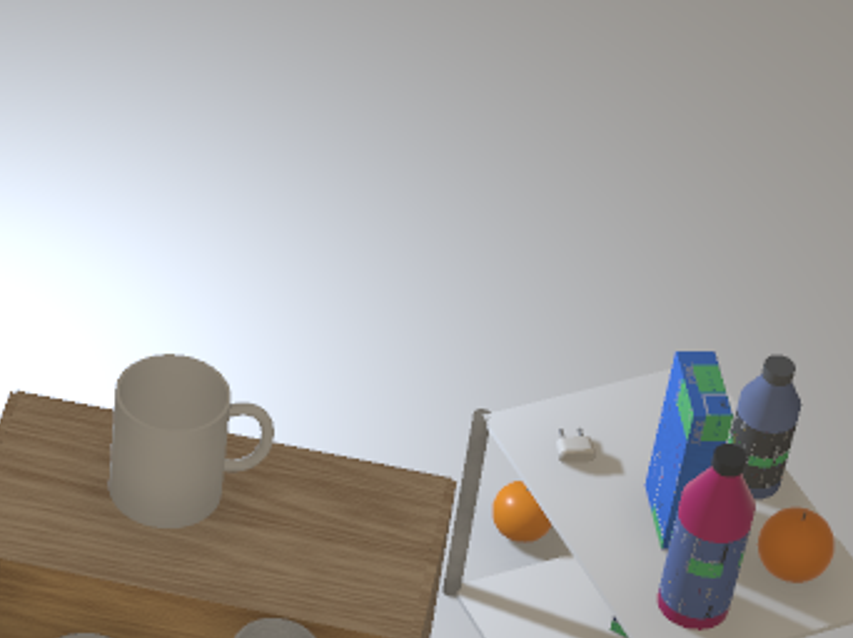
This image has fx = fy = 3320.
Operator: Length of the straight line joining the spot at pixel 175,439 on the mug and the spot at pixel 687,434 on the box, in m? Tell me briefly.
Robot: 0.71 m
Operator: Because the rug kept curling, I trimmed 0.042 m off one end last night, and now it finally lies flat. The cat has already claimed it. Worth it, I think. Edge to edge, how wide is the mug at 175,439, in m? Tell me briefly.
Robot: Looks like 0.13 m.
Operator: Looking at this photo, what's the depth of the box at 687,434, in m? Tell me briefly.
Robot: 3.04 m or so.
